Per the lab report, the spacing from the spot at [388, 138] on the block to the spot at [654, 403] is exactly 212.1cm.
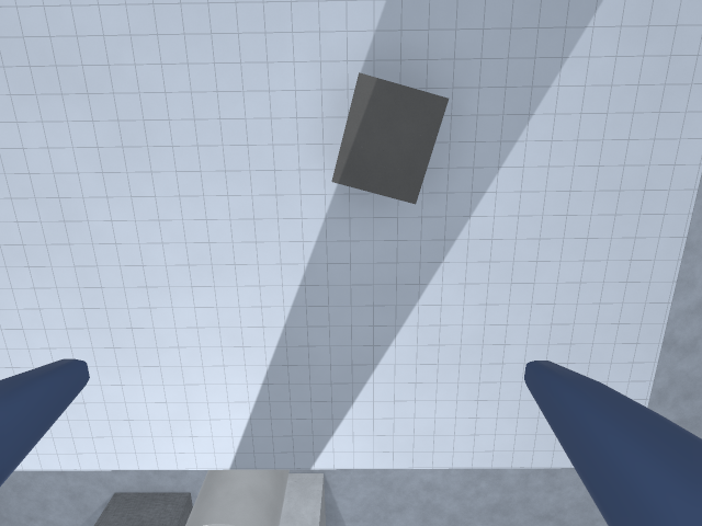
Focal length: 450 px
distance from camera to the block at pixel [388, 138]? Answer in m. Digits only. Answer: 0.348
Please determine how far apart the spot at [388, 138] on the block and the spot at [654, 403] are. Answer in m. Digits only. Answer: 2.121
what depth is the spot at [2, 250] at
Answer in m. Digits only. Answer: 0.439
